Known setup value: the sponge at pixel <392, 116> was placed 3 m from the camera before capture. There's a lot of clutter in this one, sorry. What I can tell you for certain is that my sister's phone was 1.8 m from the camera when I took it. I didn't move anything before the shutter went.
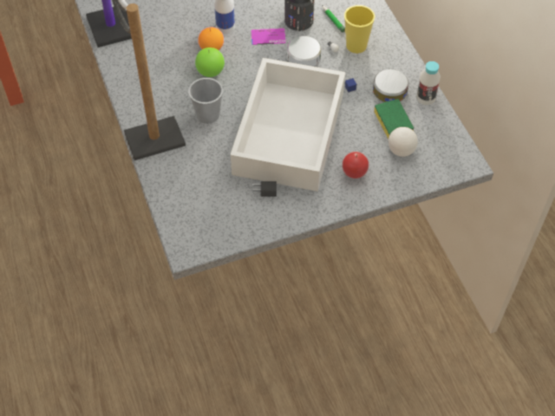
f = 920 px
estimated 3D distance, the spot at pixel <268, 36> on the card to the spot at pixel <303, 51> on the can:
0.2 m
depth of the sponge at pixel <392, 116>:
3 m
